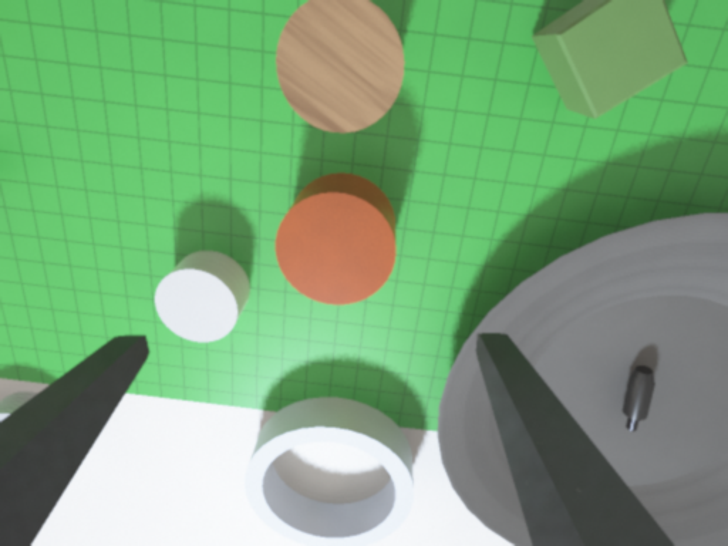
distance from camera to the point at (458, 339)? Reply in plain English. Depth: 25.2 cm.
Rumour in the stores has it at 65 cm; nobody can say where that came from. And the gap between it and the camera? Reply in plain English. 25.2 cm from the camera.
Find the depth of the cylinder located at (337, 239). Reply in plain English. It's roughly 19.6 cm from the lens.
